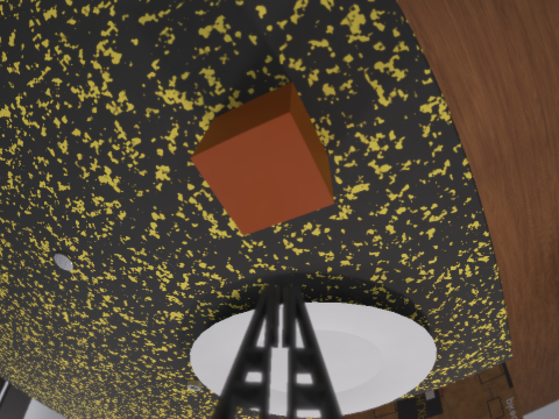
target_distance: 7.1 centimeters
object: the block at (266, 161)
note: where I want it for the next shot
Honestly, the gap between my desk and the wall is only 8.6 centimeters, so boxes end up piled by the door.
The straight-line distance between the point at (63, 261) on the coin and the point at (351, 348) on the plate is 28.5 centimeters.
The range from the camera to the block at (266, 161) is 14.9 centimeters.
